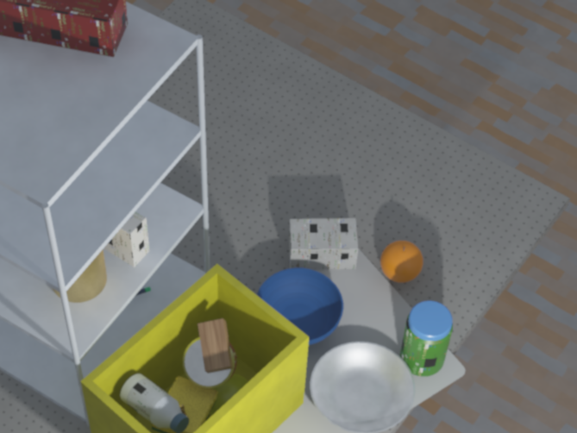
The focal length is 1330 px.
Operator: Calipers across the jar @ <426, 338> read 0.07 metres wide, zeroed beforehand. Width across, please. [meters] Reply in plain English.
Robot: 0.07 metres wide.
